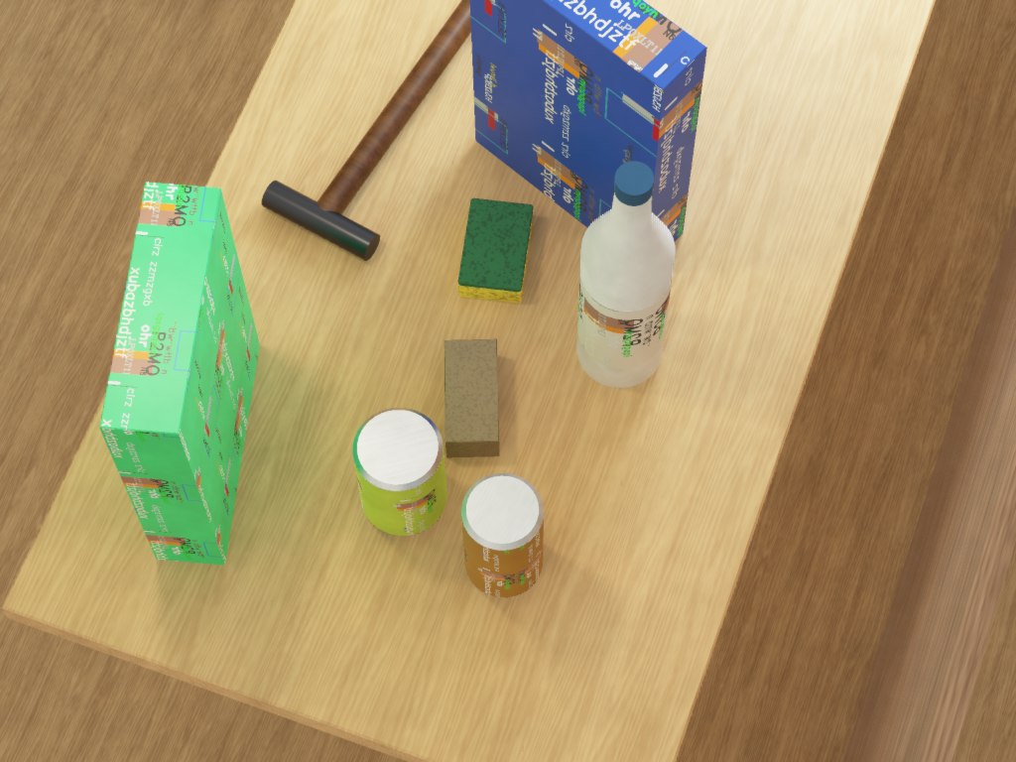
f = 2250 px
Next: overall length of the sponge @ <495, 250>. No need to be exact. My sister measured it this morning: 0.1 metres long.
0.1 metres

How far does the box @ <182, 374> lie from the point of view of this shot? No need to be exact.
1.8 metres

